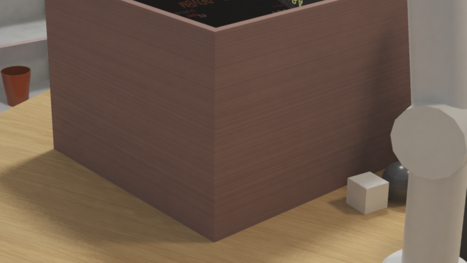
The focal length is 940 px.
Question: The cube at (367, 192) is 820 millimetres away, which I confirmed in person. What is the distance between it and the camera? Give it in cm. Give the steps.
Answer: Distance ≈ 82.0 cm (given)
So the depth is 82.0 cm.
